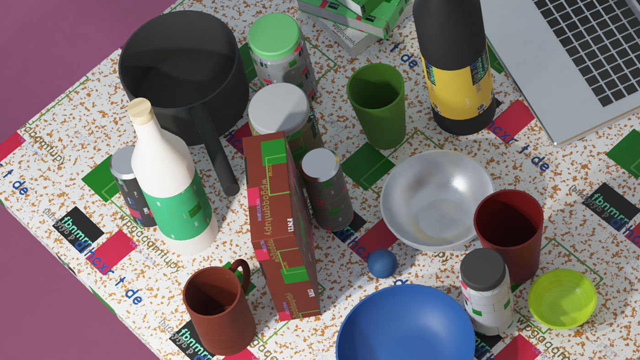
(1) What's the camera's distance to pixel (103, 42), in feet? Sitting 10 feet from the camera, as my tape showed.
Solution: 10 feet
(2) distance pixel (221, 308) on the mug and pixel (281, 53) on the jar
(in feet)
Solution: 0.9 feet
